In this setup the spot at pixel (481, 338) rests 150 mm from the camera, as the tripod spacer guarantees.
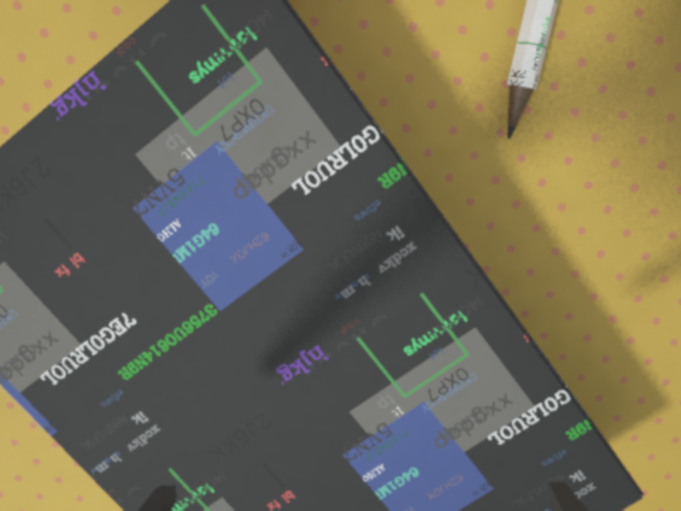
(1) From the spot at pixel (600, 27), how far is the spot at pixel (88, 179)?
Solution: 135 mm
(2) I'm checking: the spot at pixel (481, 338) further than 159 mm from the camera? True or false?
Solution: false
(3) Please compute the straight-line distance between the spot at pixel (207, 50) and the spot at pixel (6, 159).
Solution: 55 mm
